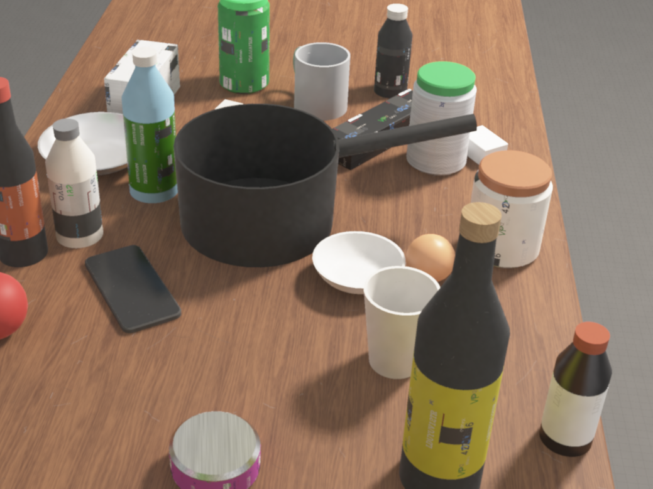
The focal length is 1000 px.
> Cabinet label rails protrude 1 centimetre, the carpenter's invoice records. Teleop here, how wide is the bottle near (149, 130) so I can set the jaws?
around 6.4 centimetres
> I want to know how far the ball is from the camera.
around 113.4 centimetres
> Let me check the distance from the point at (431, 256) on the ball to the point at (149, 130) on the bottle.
around 38.1 centimetres
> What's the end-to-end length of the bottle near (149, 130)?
around 20.7 centimetres
